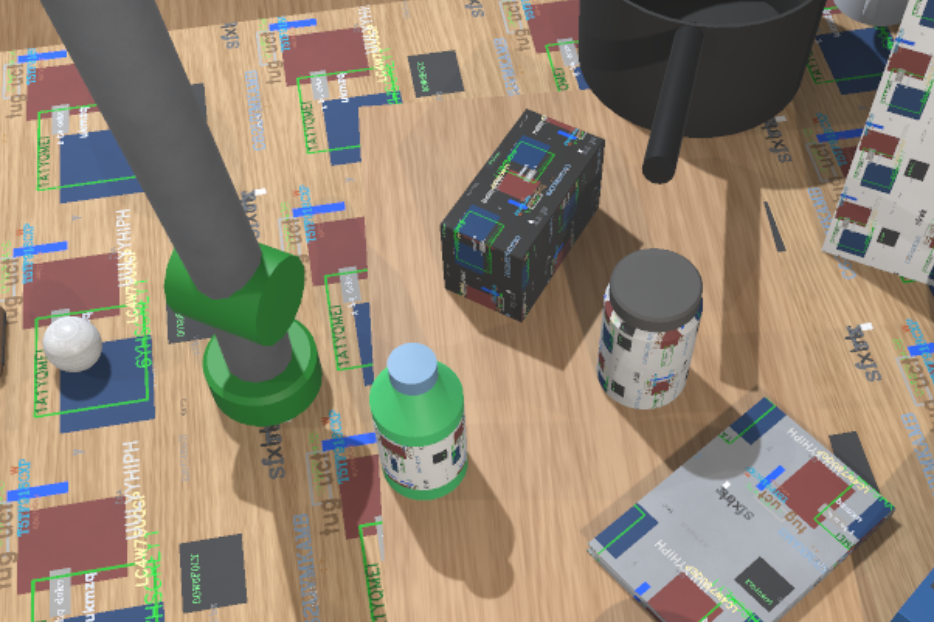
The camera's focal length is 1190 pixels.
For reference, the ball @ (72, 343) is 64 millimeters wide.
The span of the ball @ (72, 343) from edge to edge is 64 millimeters.
